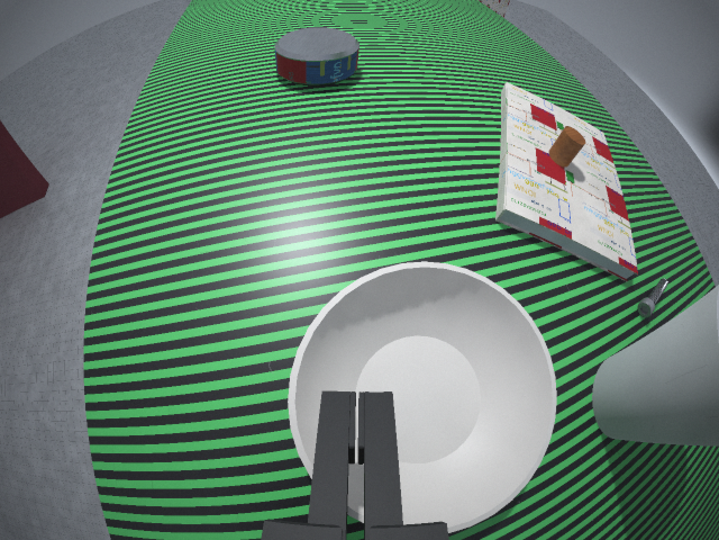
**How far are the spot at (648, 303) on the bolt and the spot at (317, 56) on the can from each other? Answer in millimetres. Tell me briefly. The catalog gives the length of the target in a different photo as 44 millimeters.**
The distance is about 356 millimetres.

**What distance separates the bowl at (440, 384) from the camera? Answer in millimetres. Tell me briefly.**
It's 159 millimetres away.

